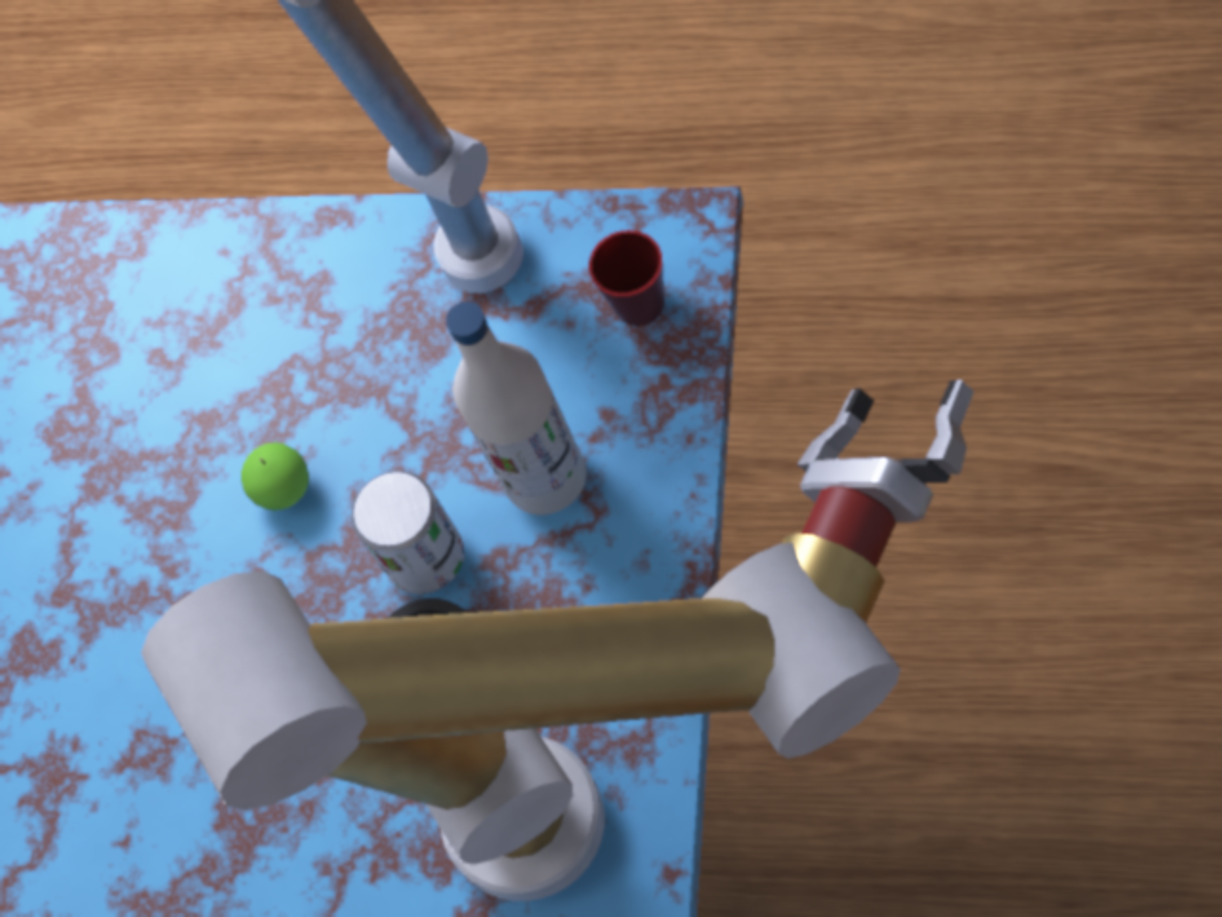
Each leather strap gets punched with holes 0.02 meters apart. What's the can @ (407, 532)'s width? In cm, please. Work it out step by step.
Depth ≈ 183.2 cm
Edges: (375, 556), (442, 506)
Apparent size = √((442 - 375)² + (556 - 506)²) = 84 px
Focal length ≈ 2170 px
Actual size = depth · apparent size / focal length = 183.2 · 84 / 2170 = 7.1 cm
